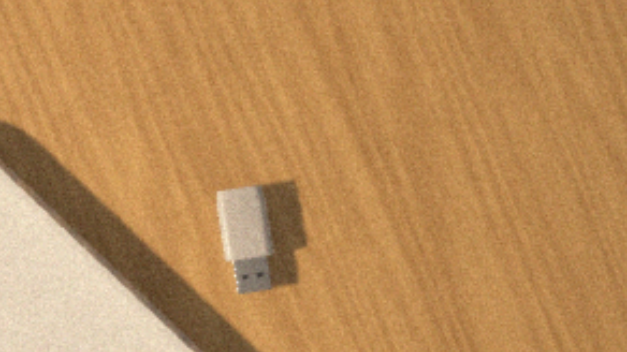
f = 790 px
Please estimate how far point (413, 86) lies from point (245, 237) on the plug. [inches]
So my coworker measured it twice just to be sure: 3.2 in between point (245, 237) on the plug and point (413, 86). 3.2 in.
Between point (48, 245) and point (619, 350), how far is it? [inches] Approximately 8.2 in.
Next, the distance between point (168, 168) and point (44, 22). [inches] Approximately 2.7 in.
